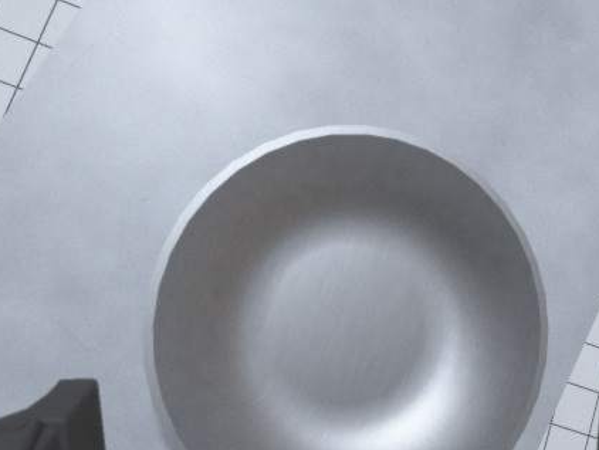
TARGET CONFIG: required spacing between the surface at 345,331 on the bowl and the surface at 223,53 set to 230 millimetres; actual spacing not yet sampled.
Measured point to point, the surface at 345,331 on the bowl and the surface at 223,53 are 112 millimetres apart.
